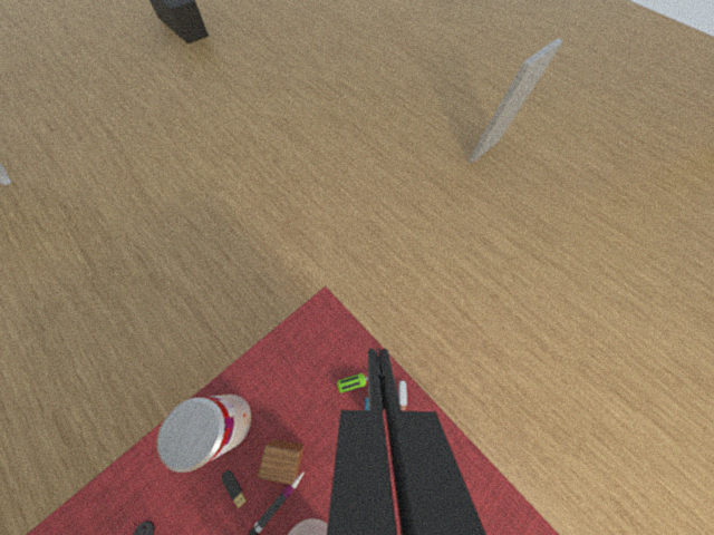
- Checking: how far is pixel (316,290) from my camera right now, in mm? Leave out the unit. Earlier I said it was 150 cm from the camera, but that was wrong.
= 1202
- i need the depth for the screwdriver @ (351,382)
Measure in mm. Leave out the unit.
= 415
